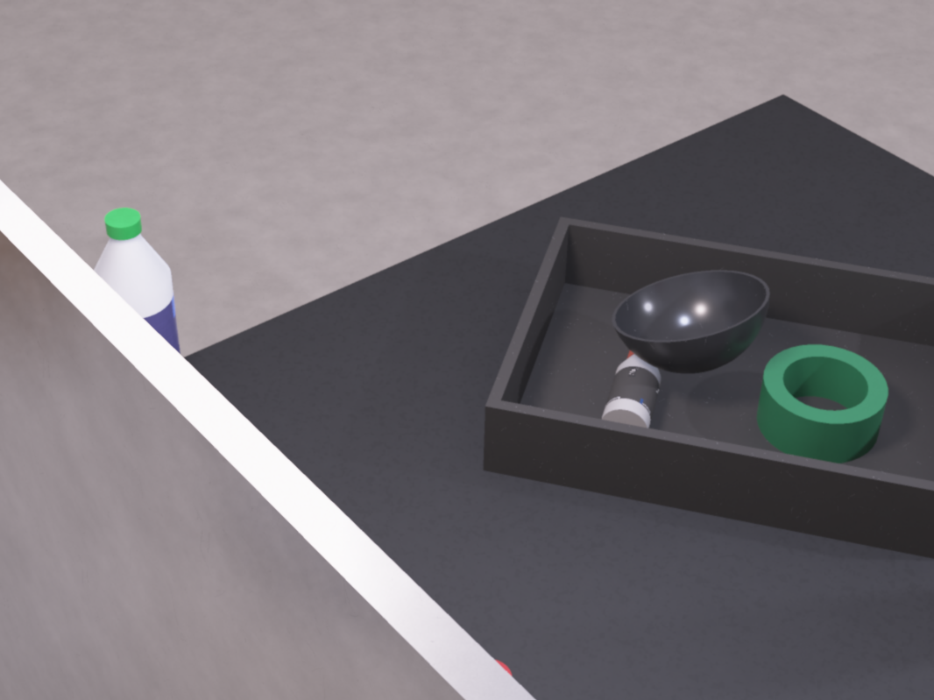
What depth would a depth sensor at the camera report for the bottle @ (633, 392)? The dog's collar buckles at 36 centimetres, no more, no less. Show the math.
Actual size ≈ 4.1 cm
Opposite edges: (612, 383), (656, 396)
Size in the image = √((656 − 612)² + (396 − 383)²) = 46 px
Focal length ≈ 1620 px
Distance from the camera = focal length × actual size / size in the image = 1620 × 4.1 / 46 = 144.4 cm
